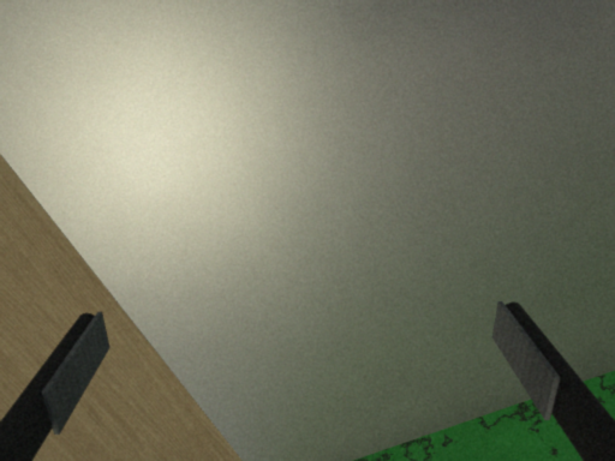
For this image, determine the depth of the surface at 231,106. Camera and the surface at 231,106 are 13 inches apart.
13 inches.

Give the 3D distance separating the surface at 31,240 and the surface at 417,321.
About 42.5 inches.

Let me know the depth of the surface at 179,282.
About 15.5 inches.

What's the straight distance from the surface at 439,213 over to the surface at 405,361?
About 6.1 inches.

